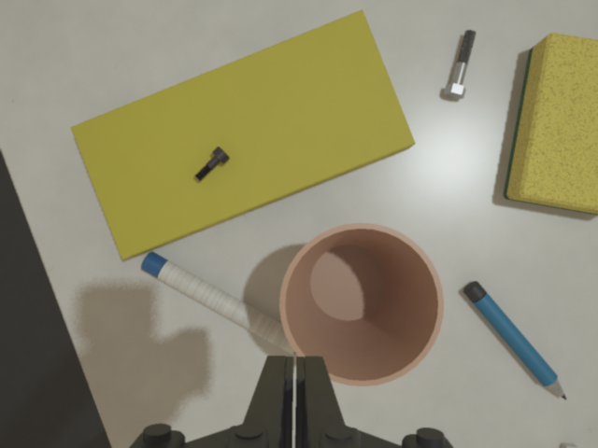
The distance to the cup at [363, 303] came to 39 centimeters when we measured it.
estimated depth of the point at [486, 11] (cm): 39.1
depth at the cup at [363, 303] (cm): 39
